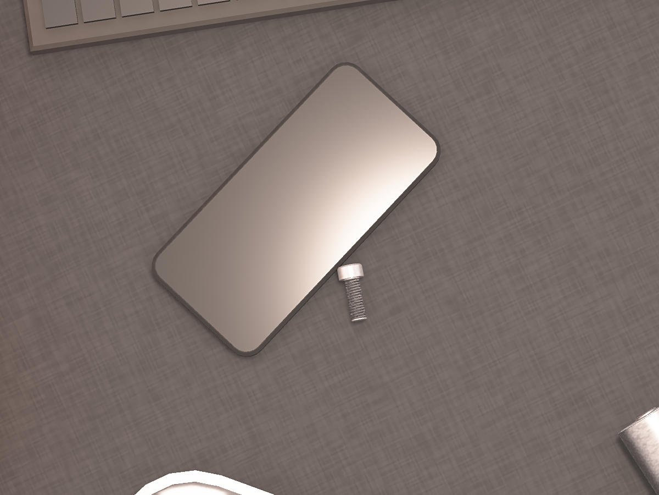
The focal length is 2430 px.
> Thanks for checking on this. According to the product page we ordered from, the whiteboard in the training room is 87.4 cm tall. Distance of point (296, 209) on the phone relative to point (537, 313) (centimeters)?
13 cm.
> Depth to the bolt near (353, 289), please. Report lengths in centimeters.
118.9 cm.
